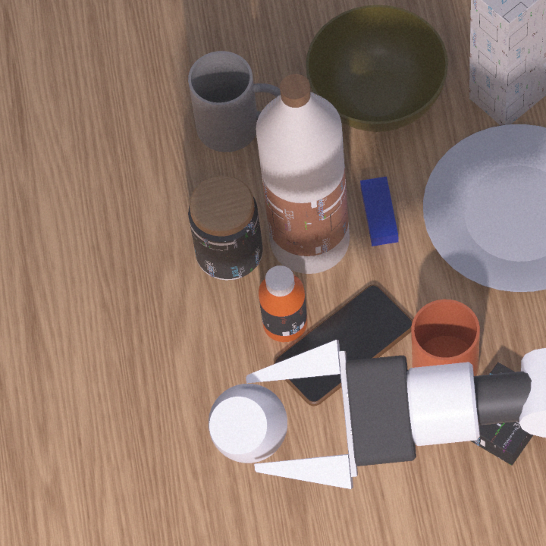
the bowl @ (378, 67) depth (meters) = 2.83
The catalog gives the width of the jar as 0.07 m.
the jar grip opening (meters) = 0.07
